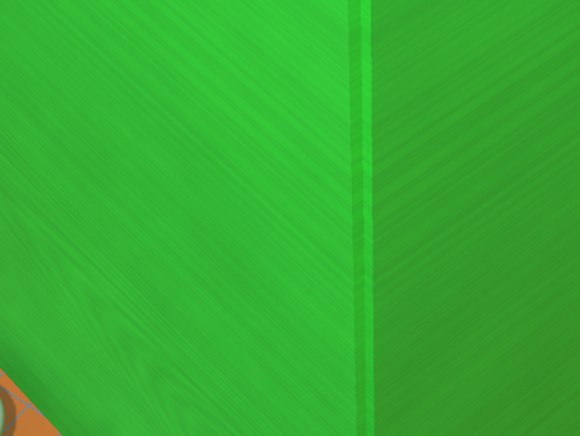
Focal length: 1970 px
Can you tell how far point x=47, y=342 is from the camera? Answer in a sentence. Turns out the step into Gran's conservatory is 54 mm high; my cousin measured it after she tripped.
The depth of point x=47, y=342 is 801 mm.
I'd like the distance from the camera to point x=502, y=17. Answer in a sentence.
In camera coordinates, point x=502, y=17 has a depth of 486 mm.
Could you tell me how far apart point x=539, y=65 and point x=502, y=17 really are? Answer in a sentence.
Between point x=539, y=65 and point x=502, y=17, the distance is 32 mm.
